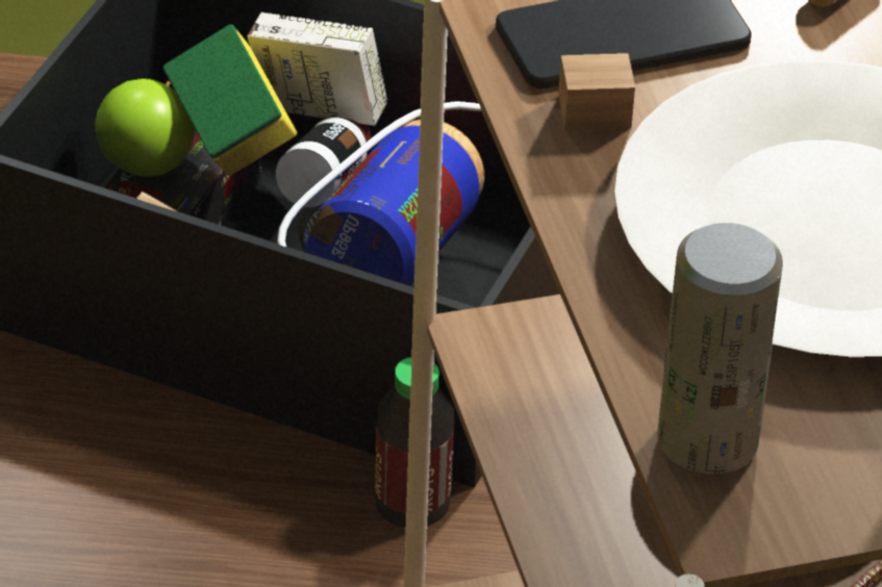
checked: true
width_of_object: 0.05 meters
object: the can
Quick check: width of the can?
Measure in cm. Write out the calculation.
Physical span = 5.0 cm (from the question)
No estimate is needed, so the answer is 5.0 cm.
